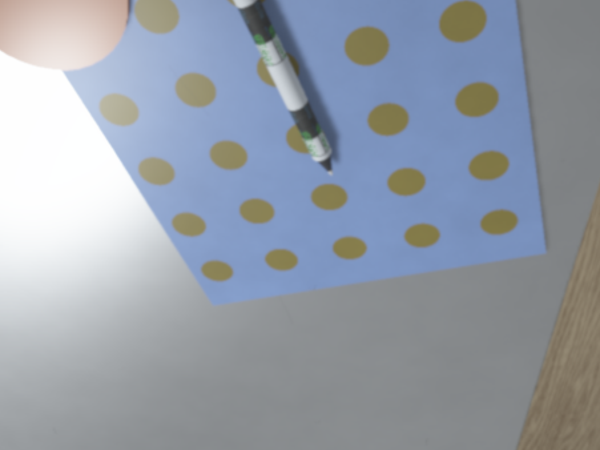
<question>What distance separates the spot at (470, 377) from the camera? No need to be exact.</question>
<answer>23 in</answer>
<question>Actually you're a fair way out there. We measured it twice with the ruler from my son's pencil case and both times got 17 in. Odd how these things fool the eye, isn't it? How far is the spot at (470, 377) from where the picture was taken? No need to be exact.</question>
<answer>17 in</answer>
